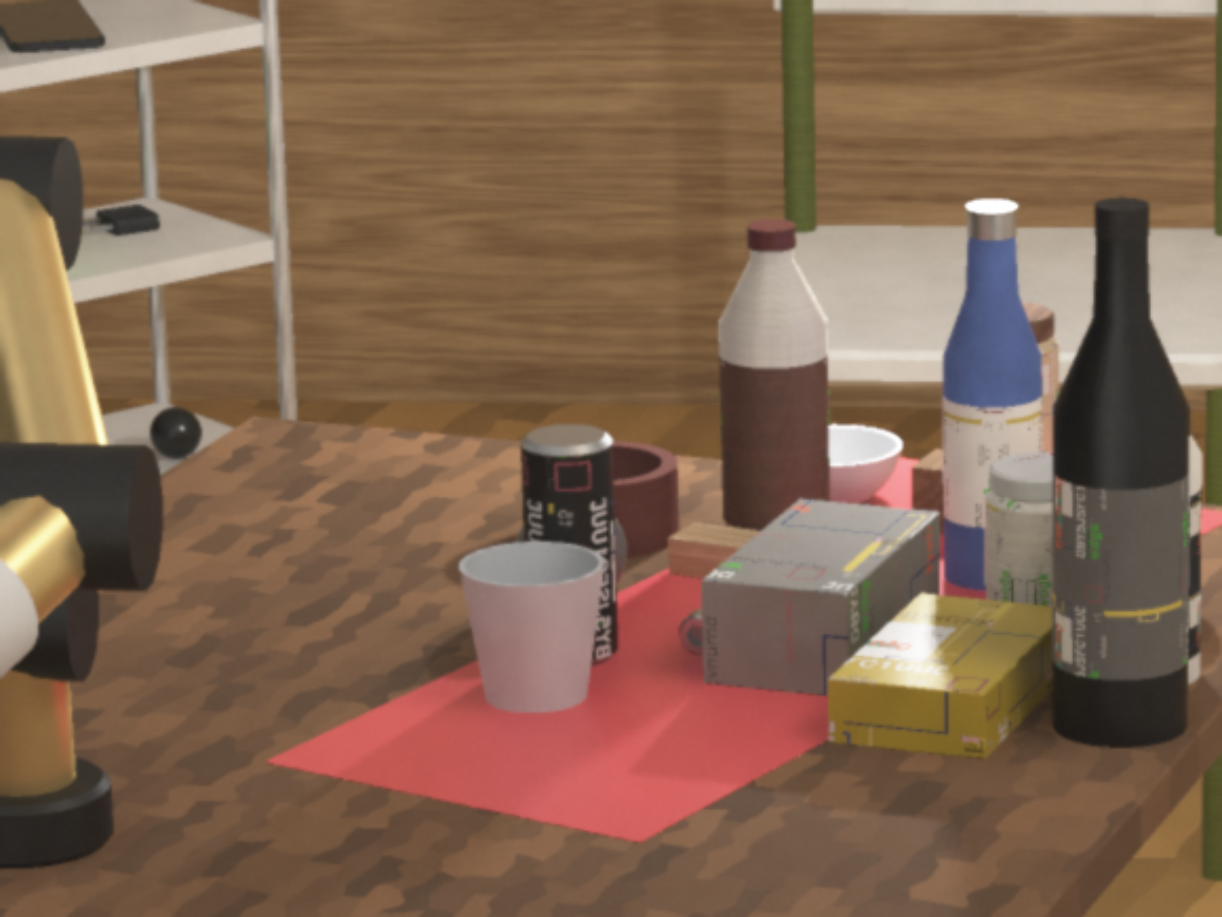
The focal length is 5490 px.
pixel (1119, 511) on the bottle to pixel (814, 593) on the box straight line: 0.21 m
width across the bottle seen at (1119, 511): 0.08 m
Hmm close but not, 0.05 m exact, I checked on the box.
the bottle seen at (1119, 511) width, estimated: 0.05 m
